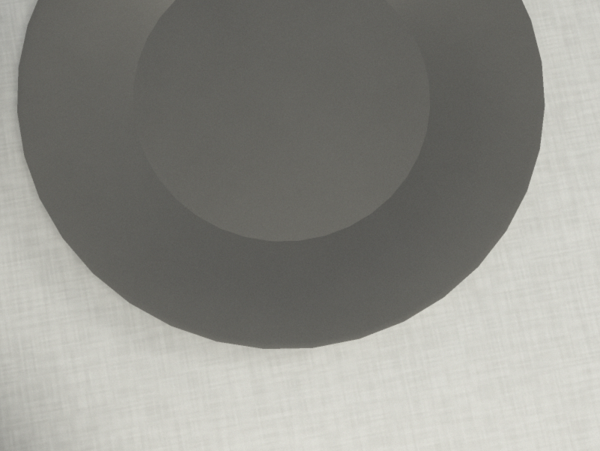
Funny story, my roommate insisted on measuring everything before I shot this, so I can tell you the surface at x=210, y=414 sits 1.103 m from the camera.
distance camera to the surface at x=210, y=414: 1.103 m.
